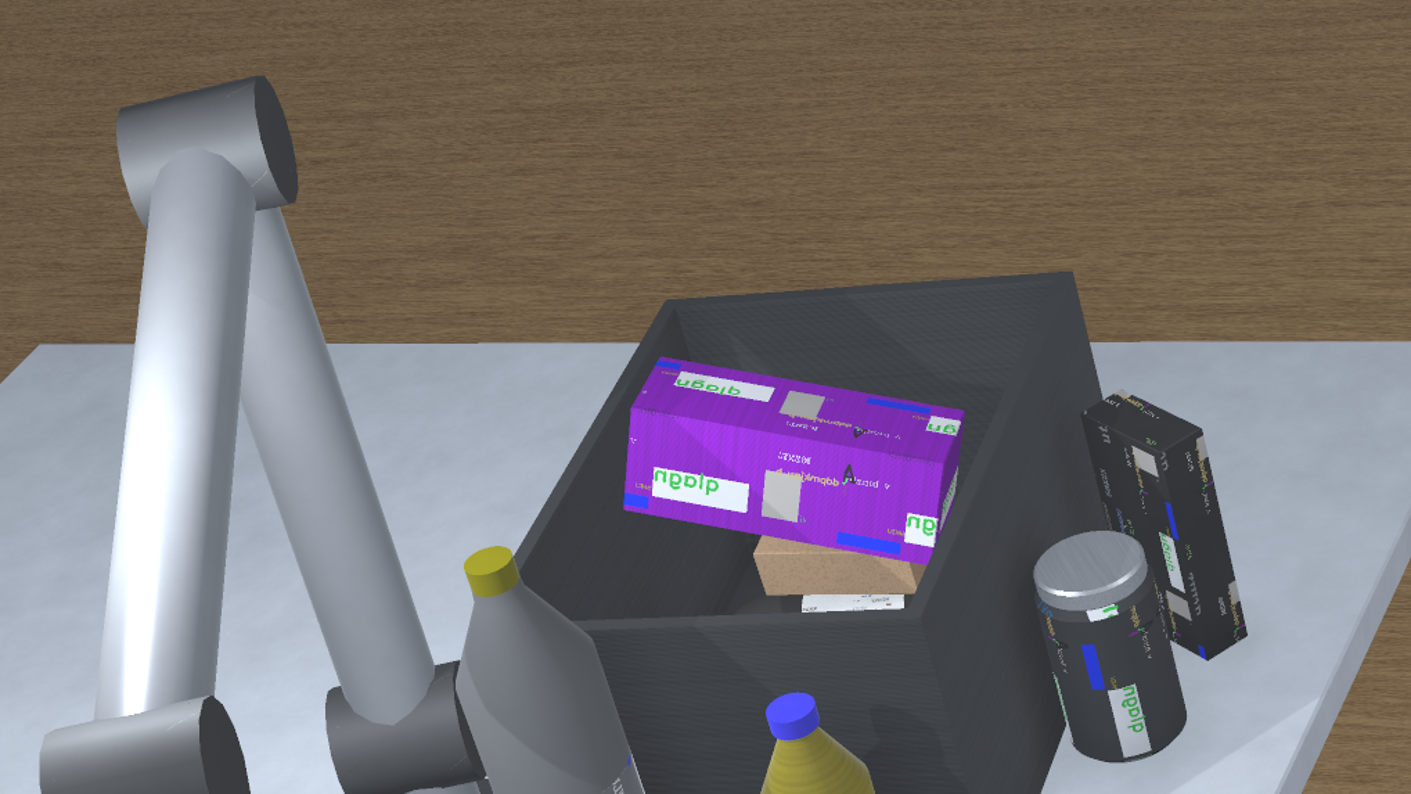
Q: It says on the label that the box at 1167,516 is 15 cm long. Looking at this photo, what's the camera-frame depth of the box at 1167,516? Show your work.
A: True size = 15.0 cm (your figure)
Edge pixels: (1135, 396), (1197, 655)
Size in pixels = sqrt((1197 - 1135)**2 + (655 - 396)**2) = 266 px
Focal length ~ 3760 px
Distance = focal length * true size / size in pixels = 3760 * 15.0 / 266 = 212.0 cm
